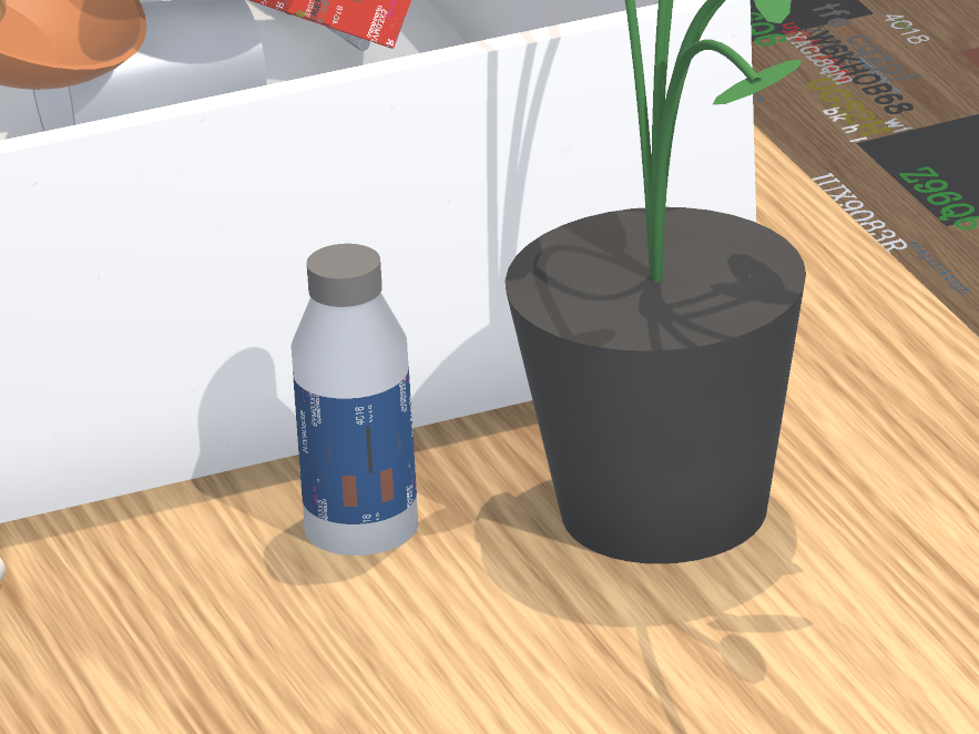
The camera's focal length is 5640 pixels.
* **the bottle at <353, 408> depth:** 2.29 m
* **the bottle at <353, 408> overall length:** 0.13 m
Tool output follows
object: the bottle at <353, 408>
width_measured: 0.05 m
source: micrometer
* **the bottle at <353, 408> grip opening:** 0.05 m
